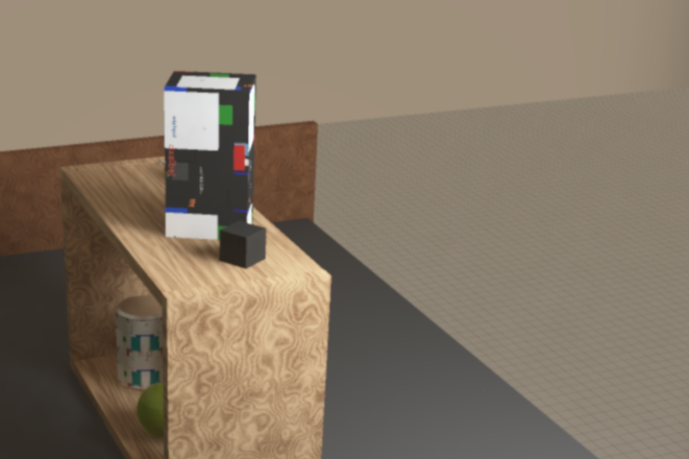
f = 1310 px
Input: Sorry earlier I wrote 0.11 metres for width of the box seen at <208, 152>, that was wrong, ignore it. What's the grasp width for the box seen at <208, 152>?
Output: 0.1 metres
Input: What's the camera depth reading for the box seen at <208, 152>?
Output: 1.45 metres
